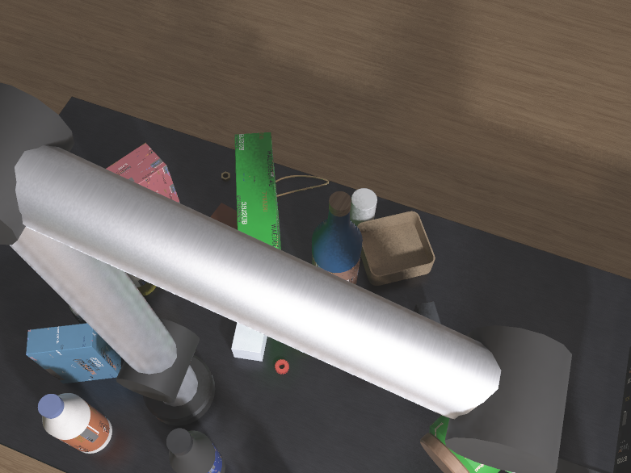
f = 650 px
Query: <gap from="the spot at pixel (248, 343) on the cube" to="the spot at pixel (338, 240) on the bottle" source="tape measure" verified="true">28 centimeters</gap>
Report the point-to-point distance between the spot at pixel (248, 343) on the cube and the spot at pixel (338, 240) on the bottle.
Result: 28 centimeters
